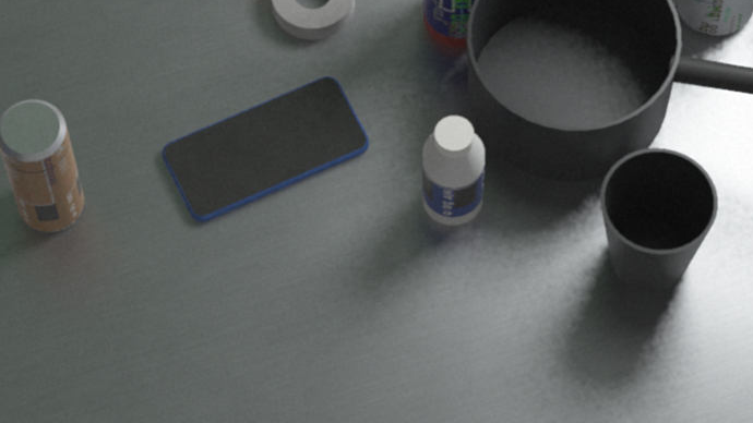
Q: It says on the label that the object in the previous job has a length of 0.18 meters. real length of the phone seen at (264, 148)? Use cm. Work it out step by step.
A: Depth ≈ 220.6 cm
Edge pixels: (177, 186), (353, 110)
Apparent size = √((353 - 177)² + (186 - 110)²) = 192 px
Focal length ≈ 2720 px
True size = depth · apparent size / focal length = 220.6 · 192 / 2720 = 15.6 cm
